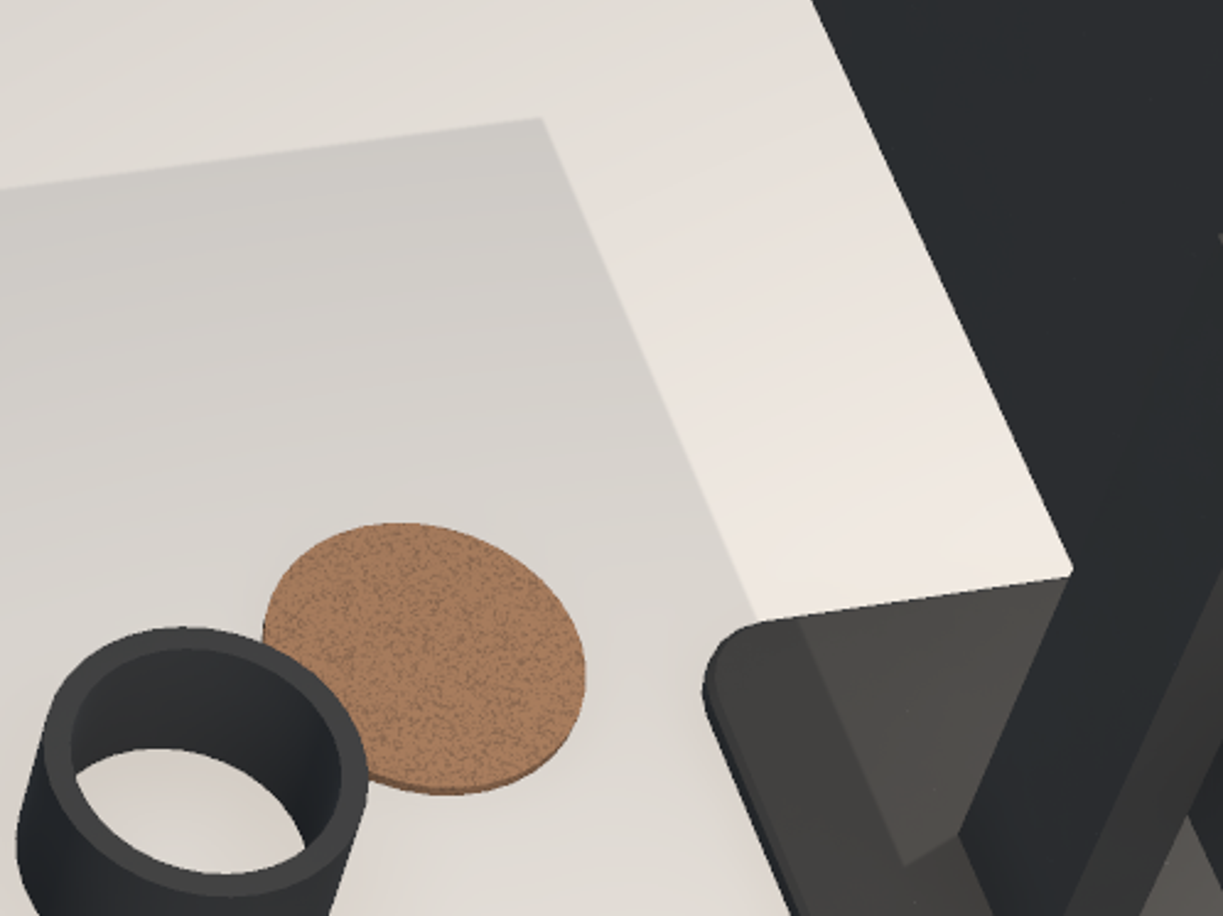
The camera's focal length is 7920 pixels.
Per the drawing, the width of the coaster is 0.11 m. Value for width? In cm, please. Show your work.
True span = 11.0 cm (your figure)
Answer: 11.0 cm
